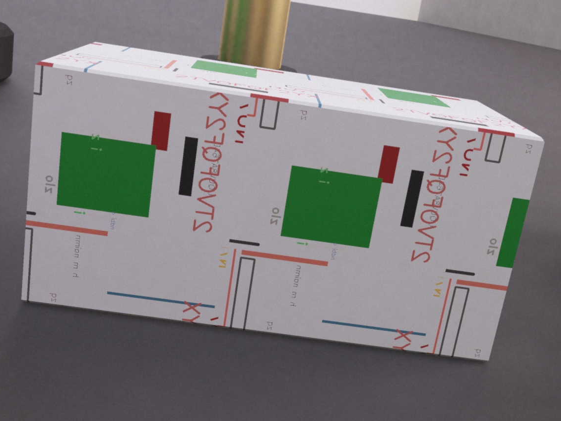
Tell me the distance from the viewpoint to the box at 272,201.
19.4 centimetres
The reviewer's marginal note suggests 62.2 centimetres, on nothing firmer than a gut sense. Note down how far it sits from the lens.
19.4 centimetres
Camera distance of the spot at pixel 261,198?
19.4 centimetres
